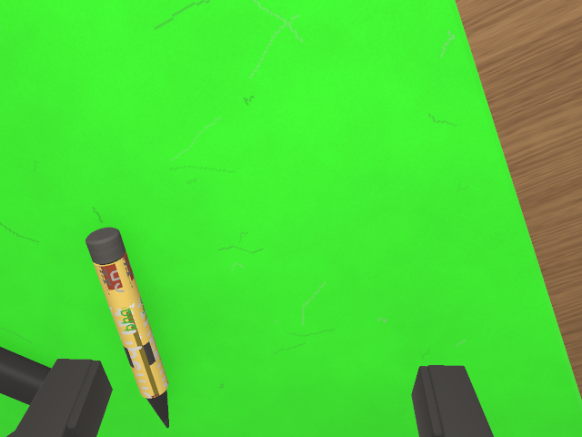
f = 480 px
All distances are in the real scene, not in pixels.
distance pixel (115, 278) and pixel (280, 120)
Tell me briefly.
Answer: About 89 mm.
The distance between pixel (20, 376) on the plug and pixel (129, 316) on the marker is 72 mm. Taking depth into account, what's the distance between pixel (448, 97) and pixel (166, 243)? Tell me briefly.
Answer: Straight line: 126 mm.
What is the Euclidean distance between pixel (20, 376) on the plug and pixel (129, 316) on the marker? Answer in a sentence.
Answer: The stated value is 72 mm.
